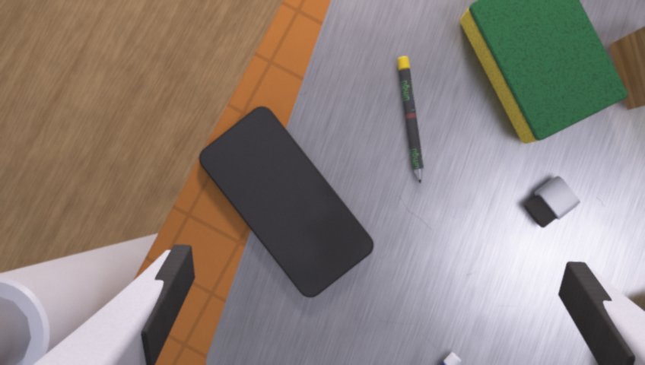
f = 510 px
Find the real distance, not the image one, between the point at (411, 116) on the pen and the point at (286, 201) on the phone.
Around 12 cm
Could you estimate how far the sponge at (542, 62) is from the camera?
Around 38 cm
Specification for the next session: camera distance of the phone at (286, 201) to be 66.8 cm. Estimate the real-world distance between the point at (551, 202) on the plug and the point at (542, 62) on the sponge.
Around 10.8 cm
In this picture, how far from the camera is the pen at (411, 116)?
Around 40.7 cm
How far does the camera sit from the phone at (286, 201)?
Around 40.9 cm
